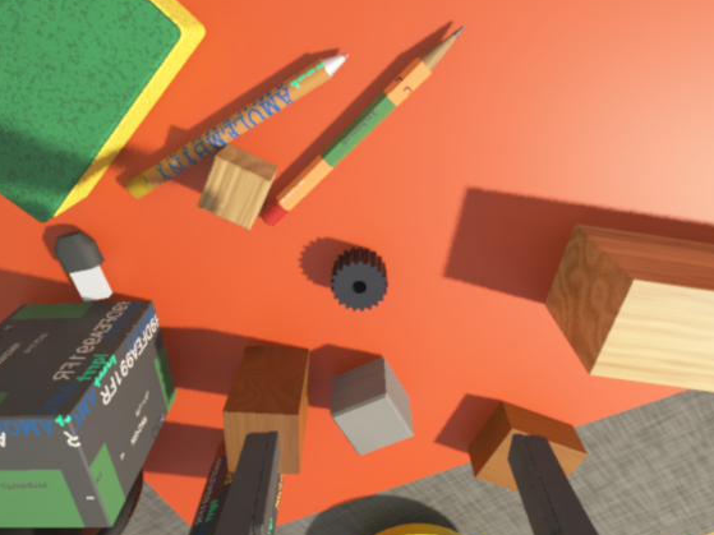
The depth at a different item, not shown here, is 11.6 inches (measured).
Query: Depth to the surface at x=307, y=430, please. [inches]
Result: 11.8
